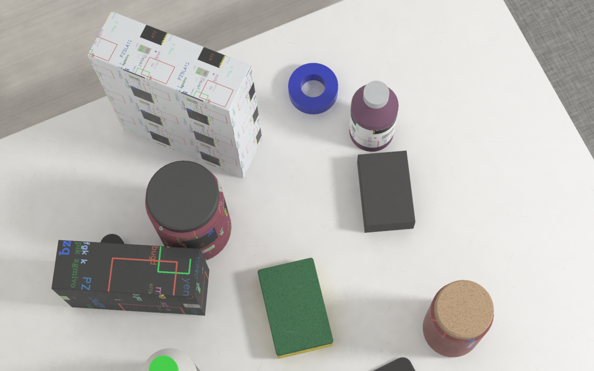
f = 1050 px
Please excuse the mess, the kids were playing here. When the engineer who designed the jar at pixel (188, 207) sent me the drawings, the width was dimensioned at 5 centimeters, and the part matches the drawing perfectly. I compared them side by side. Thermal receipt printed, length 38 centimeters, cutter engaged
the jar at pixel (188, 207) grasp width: 5 centimeters
